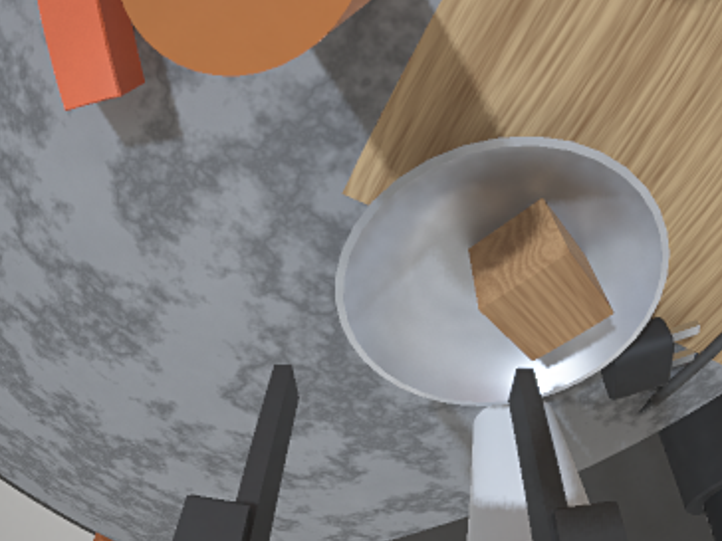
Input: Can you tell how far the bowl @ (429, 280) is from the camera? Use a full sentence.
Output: Measured from the camera, the bowl @ (429, 280) is 0.19 m away.
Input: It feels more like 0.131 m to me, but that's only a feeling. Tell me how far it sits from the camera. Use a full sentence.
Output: The z-distance from the camera to the bowl @ (429, 280) is 0.19 m.
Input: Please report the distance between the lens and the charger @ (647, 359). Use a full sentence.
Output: The charger @ (647, 359) is at a depth of 0.185 m.
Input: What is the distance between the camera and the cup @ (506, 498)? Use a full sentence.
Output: In camera coordinates, the cup @ (506, 498) has a depth of 0.19 m.
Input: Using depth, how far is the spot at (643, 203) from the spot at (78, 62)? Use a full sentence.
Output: Between the spot at (643, 203) and the spot at (78, 62), the distance is 0.202 m.
